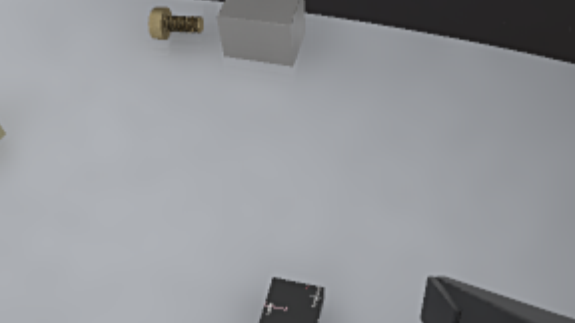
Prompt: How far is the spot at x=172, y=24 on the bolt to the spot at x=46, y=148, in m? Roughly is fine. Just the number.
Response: 0.16

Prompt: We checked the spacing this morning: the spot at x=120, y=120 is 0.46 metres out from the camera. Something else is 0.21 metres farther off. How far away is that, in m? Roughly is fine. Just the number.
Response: 0.67

